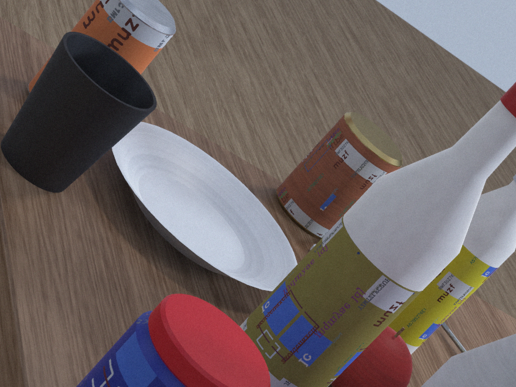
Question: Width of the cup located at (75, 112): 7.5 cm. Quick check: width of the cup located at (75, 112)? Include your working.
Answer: Physical size ≈ 7.5 cm (given)
So the width is 7.5 cm.
